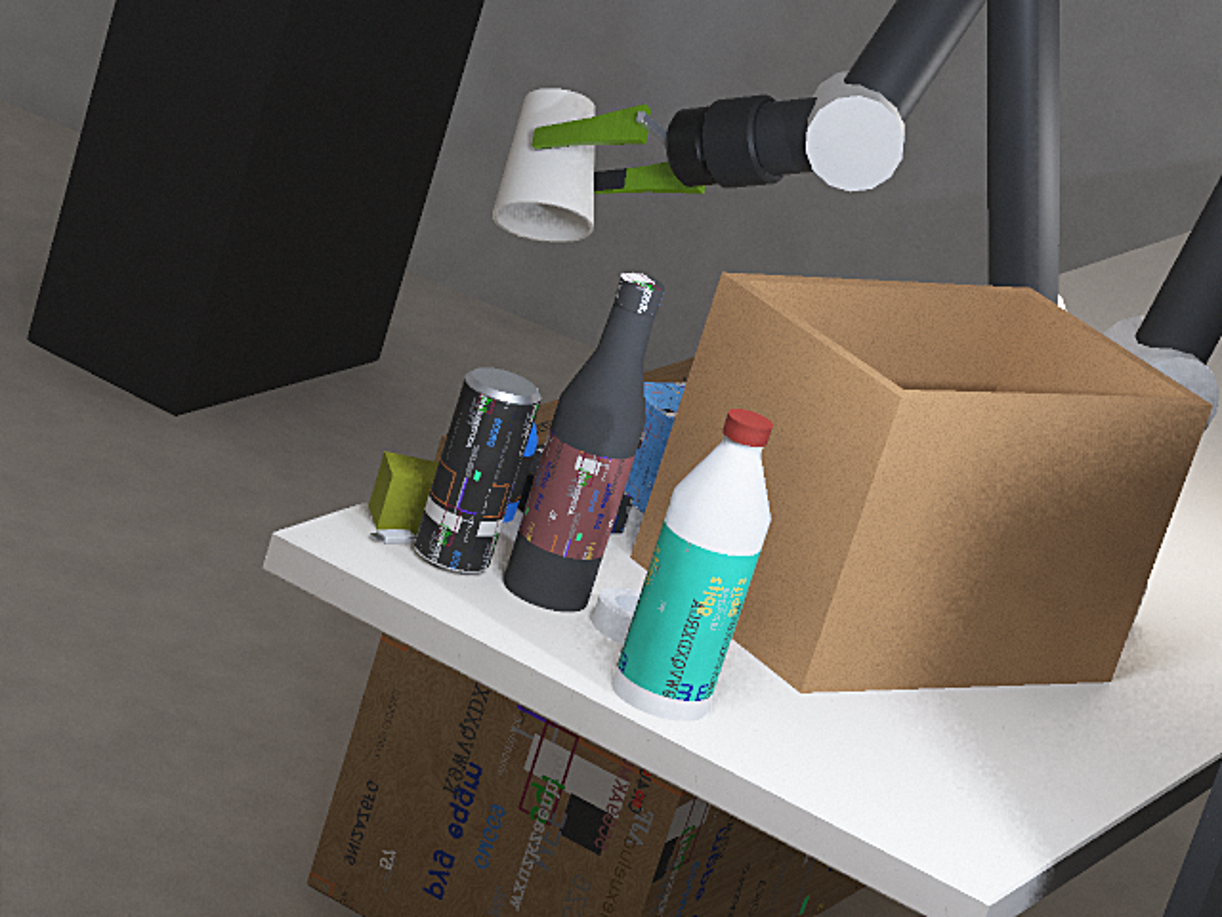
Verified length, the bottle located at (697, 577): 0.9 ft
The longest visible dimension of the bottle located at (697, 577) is 0.9 ft.
